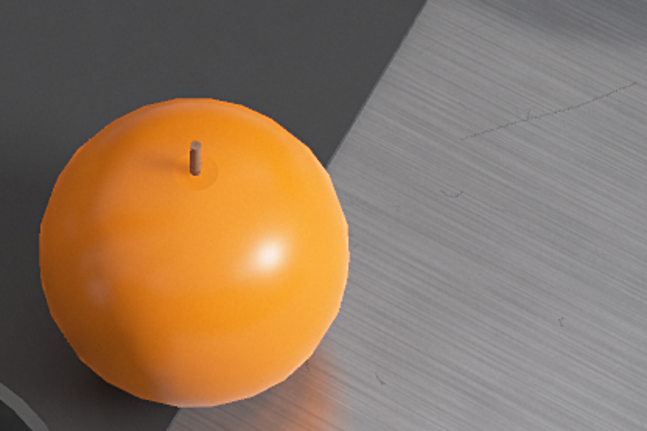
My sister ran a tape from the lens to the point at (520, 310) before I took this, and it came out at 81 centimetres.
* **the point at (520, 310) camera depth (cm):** 81
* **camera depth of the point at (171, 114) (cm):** 75.1
